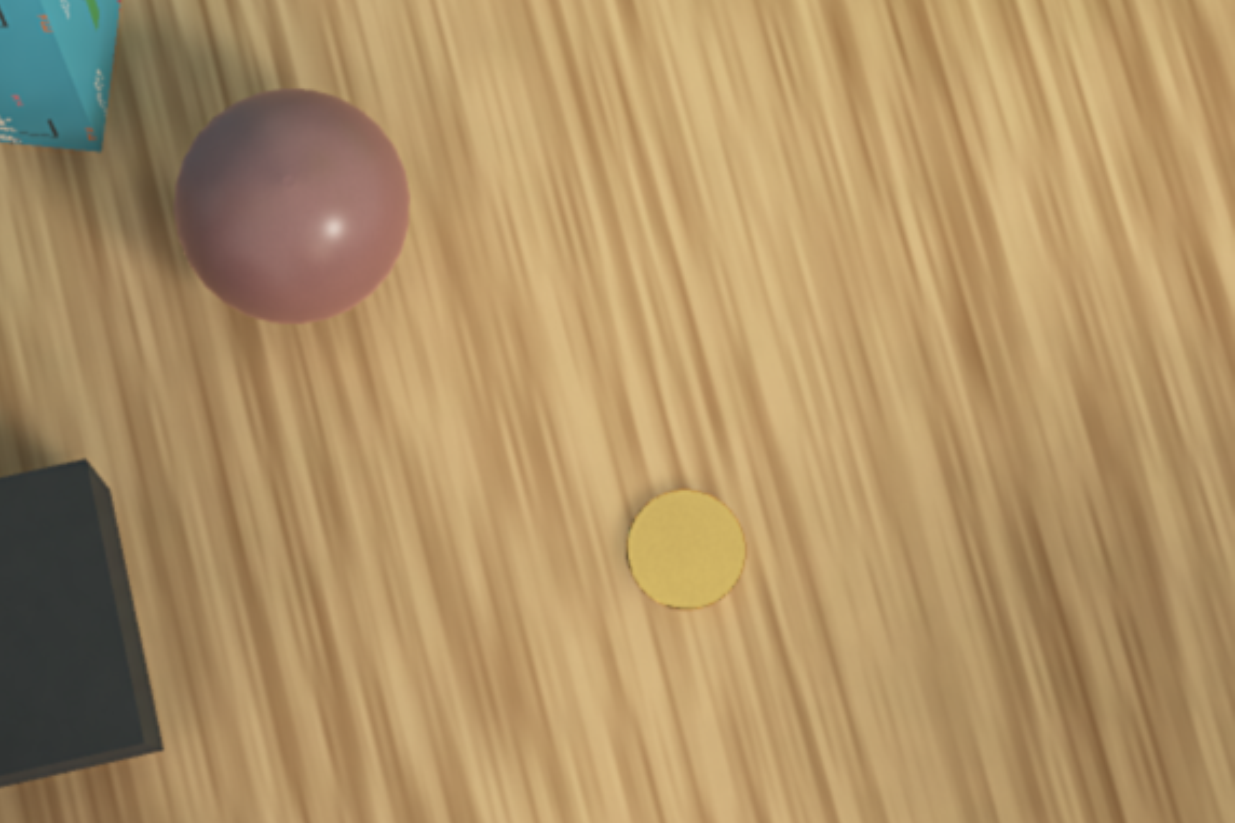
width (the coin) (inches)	0.8
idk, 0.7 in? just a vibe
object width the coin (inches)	0.8
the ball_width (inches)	1.5
